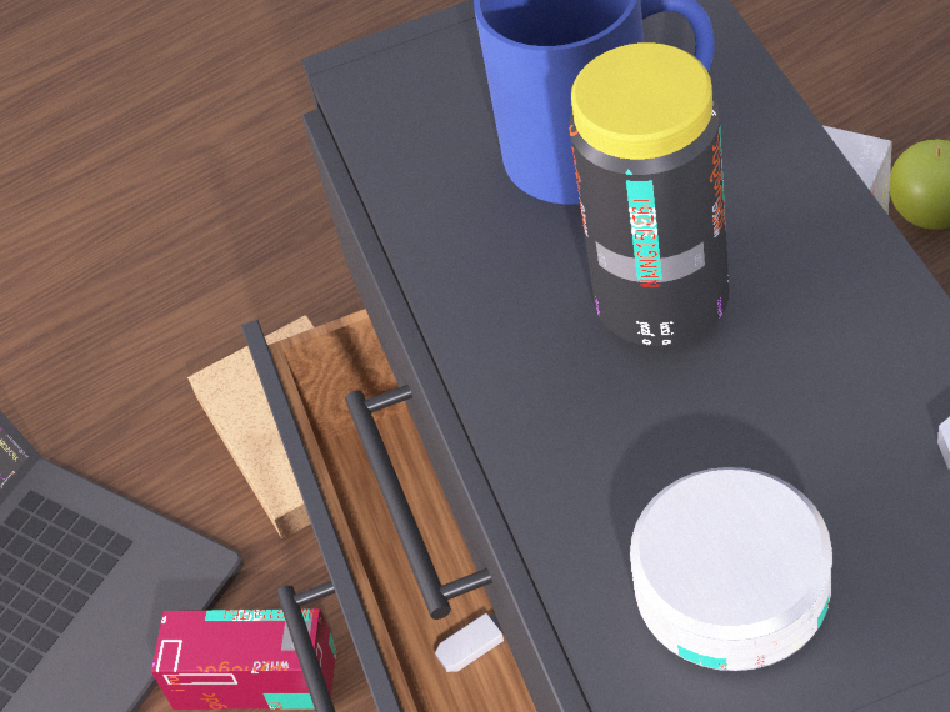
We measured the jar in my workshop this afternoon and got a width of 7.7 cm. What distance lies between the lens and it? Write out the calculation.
Physical size ≈ 7.7 cm (your figure)
Edges: (580, 203), (722, 185)
Apparent size = √((722 - 580)² + (203 - 185)²) = 143 px
Focal length ≈ 1780 px
Distance from the camera = focal length × physical size / apparent size = 1780 × 7.7 / 143 = 95.8 cm
